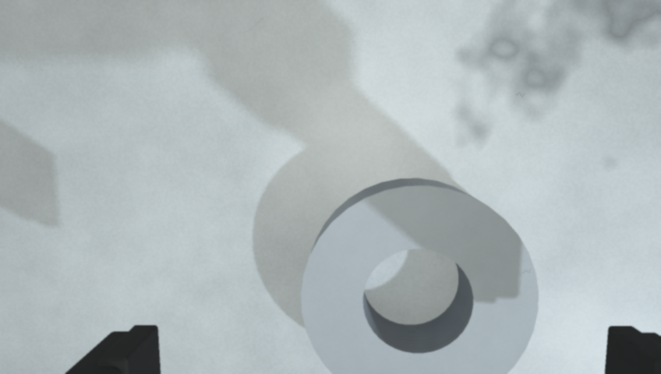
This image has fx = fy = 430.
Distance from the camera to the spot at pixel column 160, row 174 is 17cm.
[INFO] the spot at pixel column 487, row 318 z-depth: 14.6cm
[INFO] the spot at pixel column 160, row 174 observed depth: 17cm
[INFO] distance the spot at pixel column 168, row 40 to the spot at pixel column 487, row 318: 15.2cm
